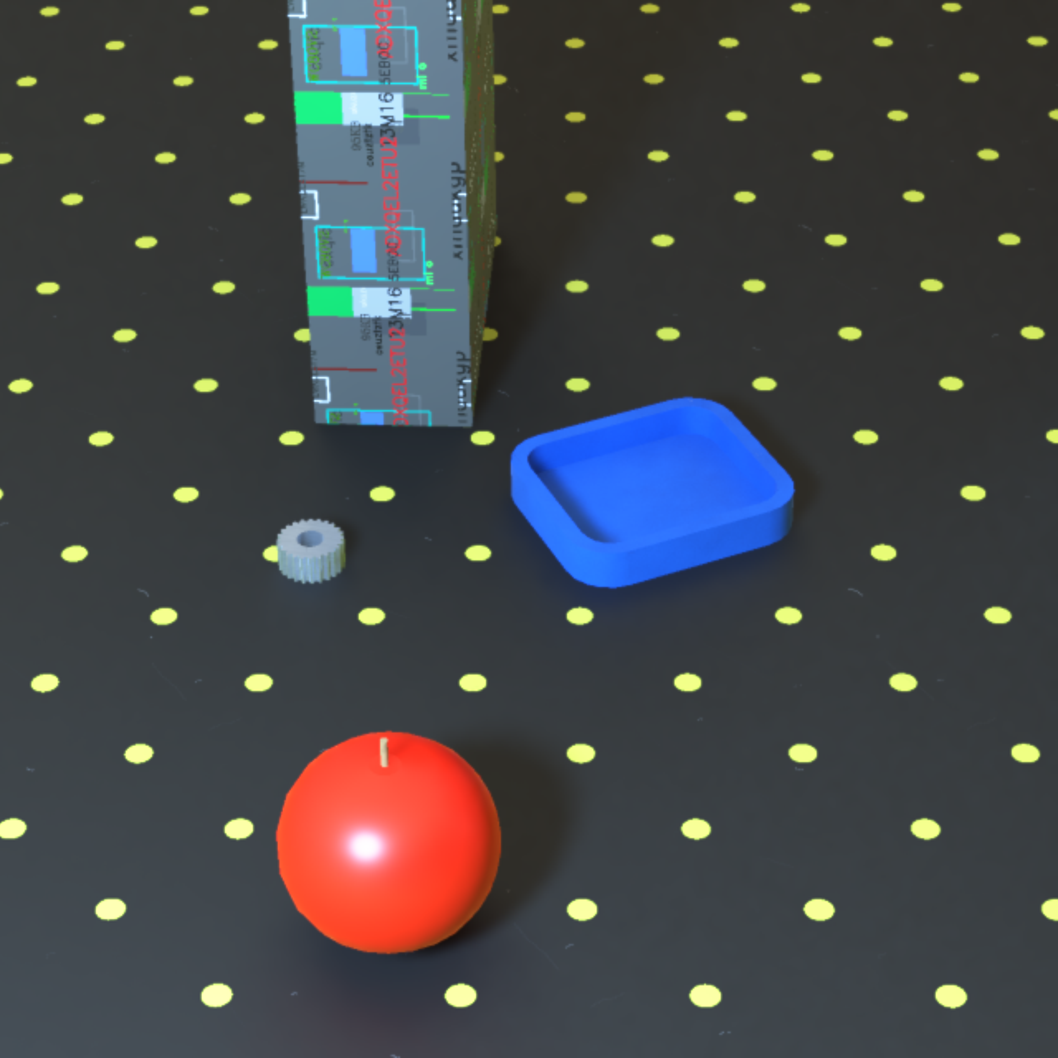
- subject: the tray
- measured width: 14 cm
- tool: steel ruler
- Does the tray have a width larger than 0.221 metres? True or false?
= false
